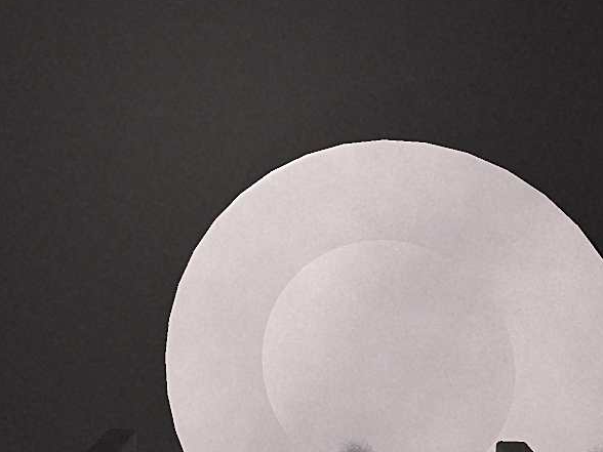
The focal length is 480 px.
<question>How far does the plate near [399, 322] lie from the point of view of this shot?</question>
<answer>20.8 centimetres</answer>
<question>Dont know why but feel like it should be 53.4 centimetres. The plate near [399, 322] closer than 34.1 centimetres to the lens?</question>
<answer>yep</answer>
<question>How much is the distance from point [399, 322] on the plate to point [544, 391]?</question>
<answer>6.2 centimetres</answer>
